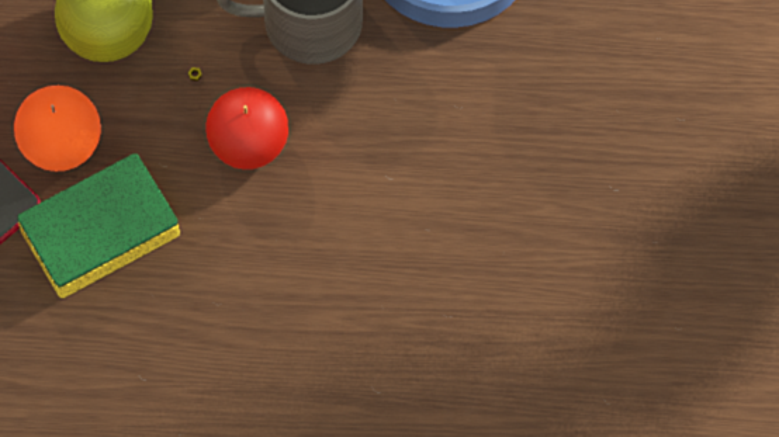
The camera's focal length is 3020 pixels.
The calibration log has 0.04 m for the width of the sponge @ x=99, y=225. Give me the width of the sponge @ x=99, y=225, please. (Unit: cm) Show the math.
Actual size ~ 4.0 cm (your figure)
No estimate is needed, so the answer is 4.0 cm.
